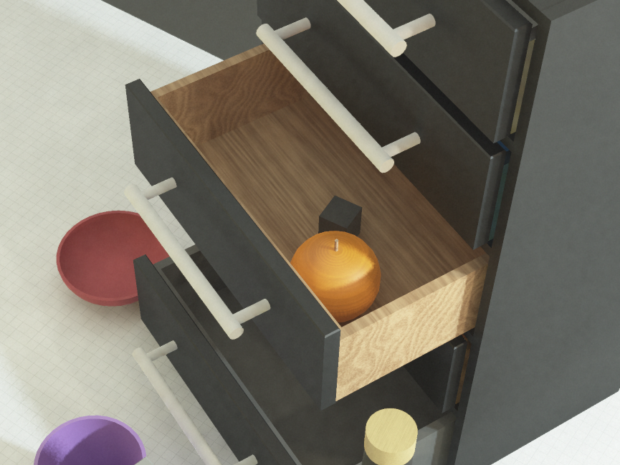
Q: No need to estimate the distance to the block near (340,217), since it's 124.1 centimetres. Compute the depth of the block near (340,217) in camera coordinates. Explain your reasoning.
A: Depth: about 124.1 cm (your figure)
Answer: 124.1 cm
